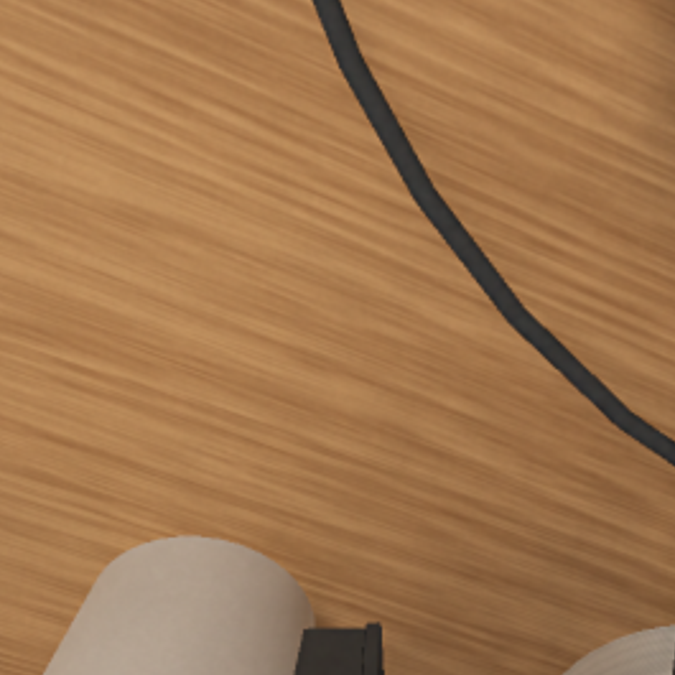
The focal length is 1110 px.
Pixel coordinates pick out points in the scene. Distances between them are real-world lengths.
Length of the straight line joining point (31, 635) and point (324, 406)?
Around 0.09 m.
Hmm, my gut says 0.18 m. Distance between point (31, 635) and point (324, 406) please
The distance is about 0.09 m.
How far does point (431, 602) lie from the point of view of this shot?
Looks like 0.24 m.
